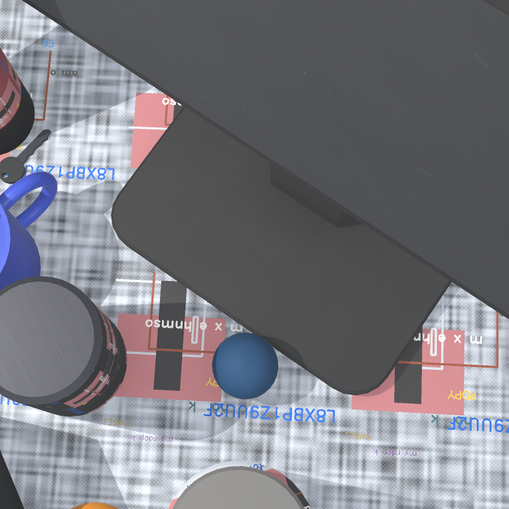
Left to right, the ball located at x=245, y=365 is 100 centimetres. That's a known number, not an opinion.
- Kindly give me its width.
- About 4.2 centimetres, going by the photo. Is 100 centimetres a typo?
